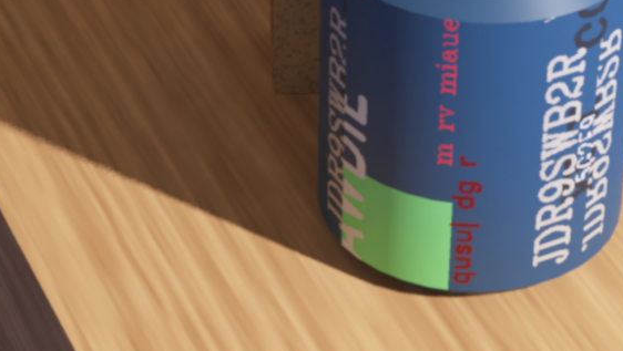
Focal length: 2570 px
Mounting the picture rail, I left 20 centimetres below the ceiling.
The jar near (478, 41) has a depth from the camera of 61.5 centimetres.
